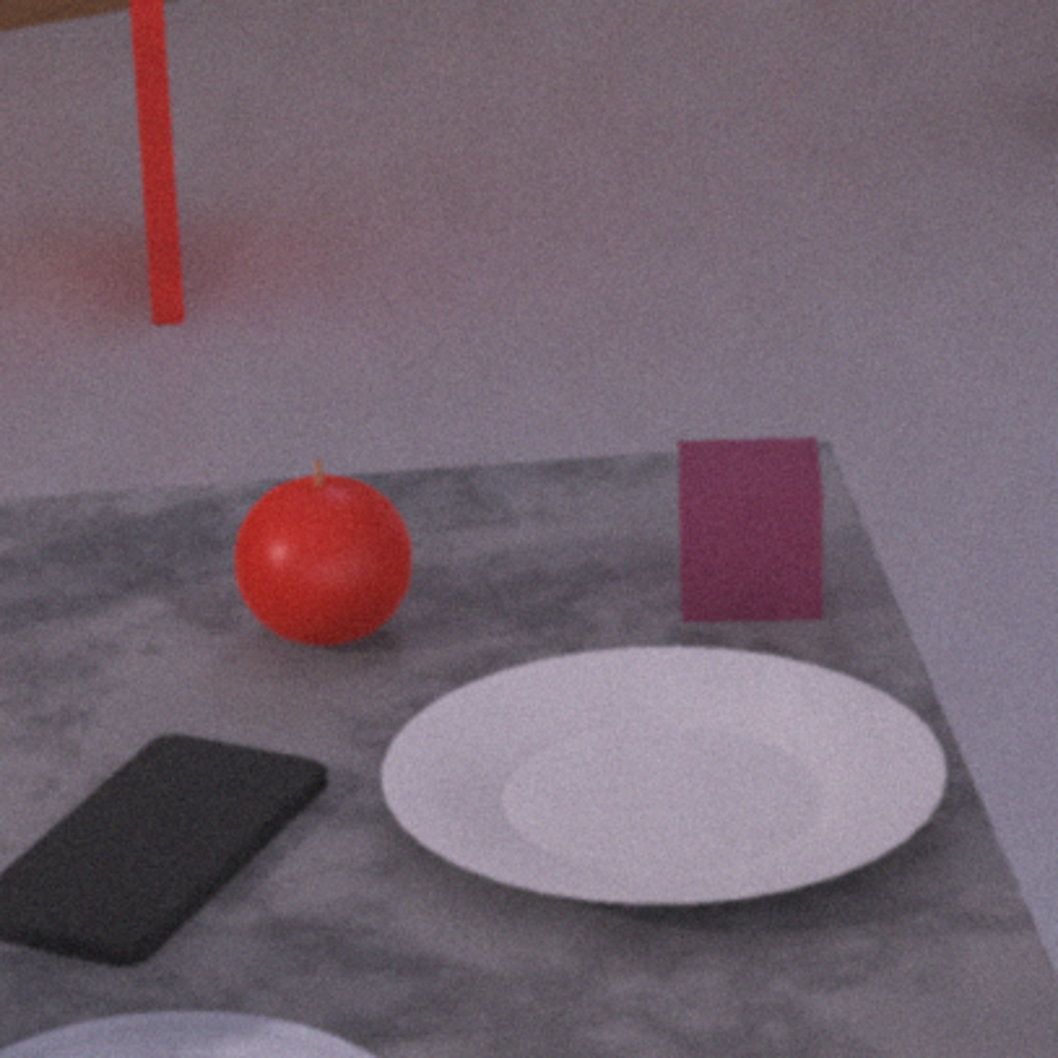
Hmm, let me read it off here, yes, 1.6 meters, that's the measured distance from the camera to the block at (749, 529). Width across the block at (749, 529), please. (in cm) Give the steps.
Distance from the camera = 160.0 cm (as stated)
Edges: (679, 531), (822, 528)
Apparent span = sqrt((822 - 679)**2 + (531 - 528)**2) = 143 px
Focal length ~ 4210 px
Actual span = distance from the camera * apparent span / focal length = 160.0 * 143 / 4210 = 5.4 cm
